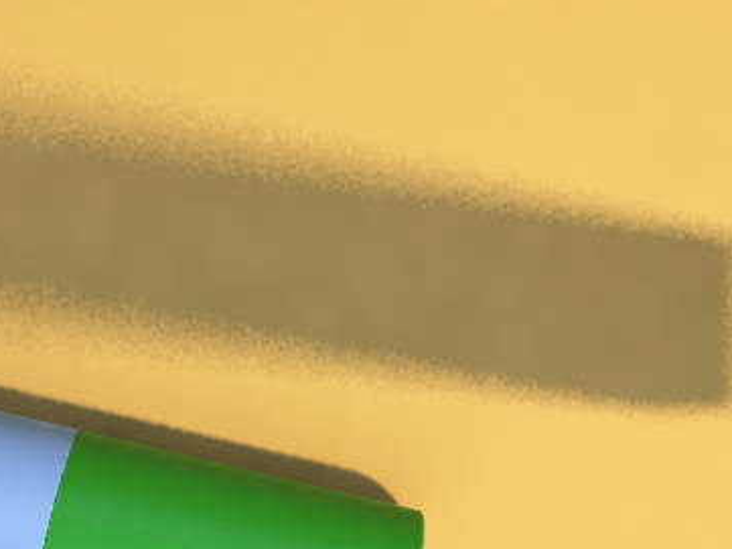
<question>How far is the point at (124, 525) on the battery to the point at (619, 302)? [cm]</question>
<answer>4.7</answer>
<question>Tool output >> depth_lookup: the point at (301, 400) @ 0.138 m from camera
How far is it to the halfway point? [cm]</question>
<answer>6.9</answer>
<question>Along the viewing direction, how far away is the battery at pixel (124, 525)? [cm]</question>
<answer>12.8</answer>
